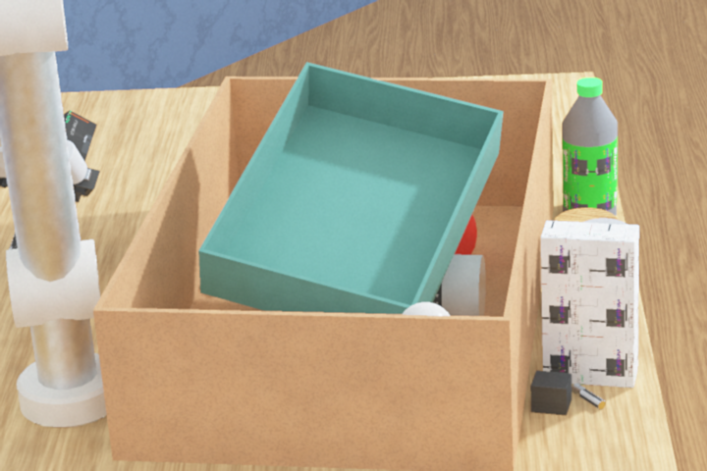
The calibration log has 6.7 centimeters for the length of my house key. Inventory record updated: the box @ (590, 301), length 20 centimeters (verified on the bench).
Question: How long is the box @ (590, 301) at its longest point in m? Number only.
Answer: 0.2

